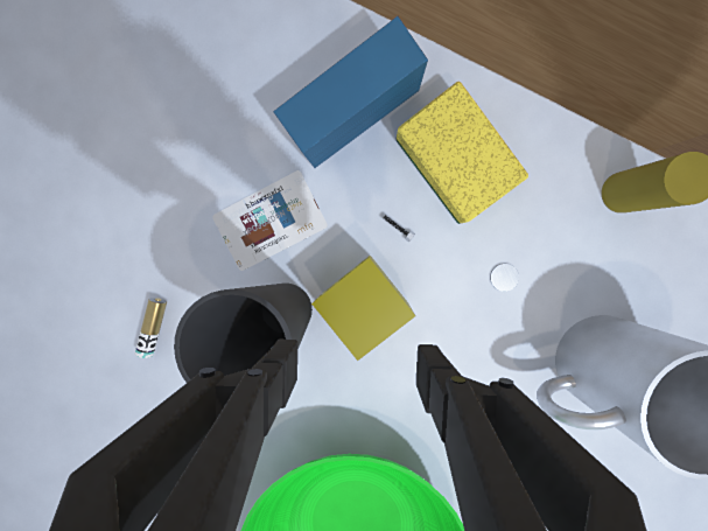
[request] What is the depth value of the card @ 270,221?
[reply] I'd estimate 29.1 centimeters.
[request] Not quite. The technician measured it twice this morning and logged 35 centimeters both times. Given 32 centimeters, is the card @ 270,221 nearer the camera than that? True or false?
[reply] False
